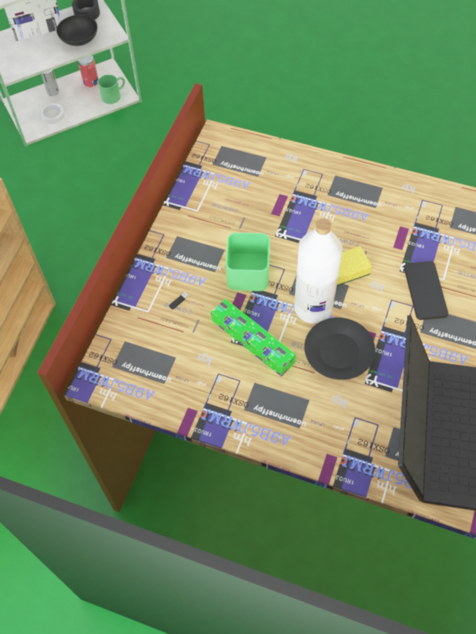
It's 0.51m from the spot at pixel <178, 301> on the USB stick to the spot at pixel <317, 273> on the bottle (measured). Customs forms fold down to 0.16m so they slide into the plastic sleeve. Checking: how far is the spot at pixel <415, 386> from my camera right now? about 2.14m
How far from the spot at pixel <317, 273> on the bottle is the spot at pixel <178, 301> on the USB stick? 0.51m
